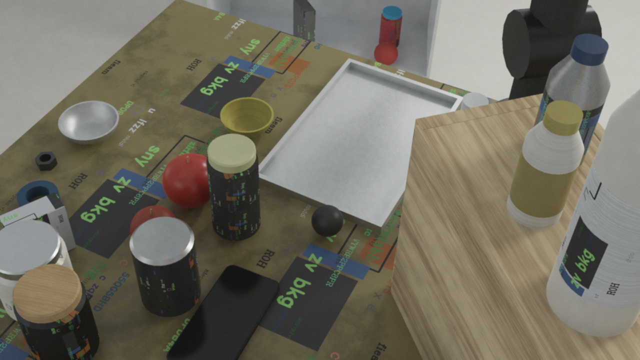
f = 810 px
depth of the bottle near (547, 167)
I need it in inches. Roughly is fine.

27 inches

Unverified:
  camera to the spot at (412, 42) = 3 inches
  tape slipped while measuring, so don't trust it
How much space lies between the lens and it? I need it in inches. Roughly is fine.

110 inches

